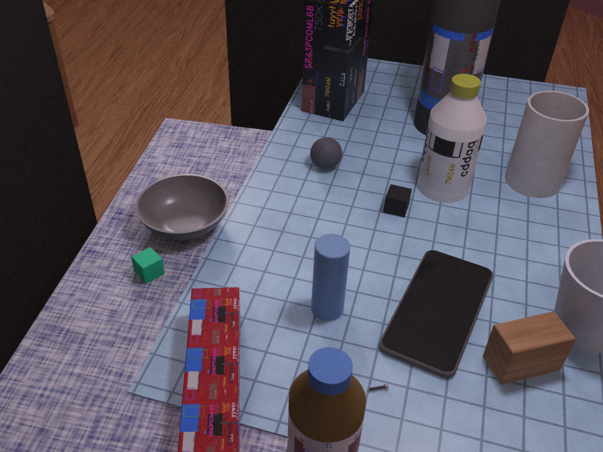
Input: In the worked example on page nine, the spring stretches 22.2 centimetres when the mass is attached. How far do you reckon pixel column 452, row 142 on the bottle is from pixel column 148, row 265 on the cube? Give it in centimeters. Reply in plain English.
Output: Looks like 35.3 centimetres.
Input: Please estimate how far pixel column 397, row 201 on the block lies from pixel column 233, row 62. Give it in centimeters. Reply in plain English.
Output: Approximately 60.8 centimetres.
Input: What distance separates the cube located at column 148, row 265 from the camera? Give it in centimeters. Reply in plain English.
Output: 64.6 centimetres or so.
